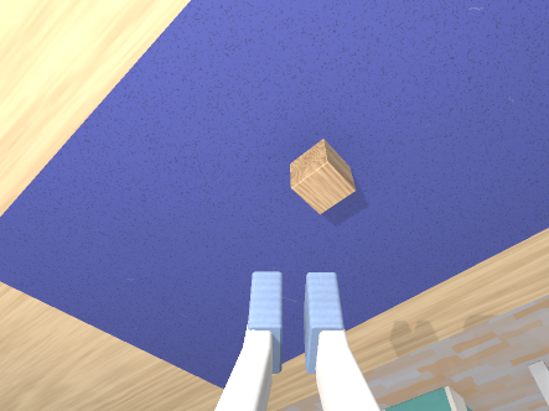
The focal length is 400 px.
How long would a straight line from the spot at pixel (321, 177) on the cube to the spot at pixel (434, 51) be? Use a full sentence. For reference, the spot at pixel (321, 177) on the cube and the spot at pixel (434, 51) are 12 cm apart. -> Measured point to point, the spot at pixel (321, 177) on the cube and the spot at pixel (434, 51) are 12 cm apart.
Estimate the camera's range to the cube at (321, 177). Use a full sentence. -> The range from the camera to the cube at (321, 177) is 30.4 cm.
